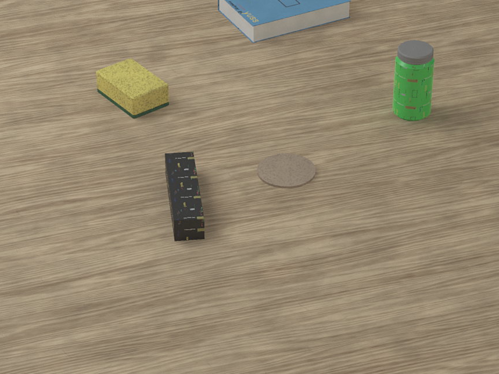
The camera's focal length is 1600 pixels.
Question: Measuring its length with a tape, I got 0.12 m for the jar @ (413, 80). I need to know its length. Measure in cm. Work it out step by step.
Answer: Actual size ≈ 12.0 cm (your figure)
There's nothing to calculate: the length is 12.0 cm.
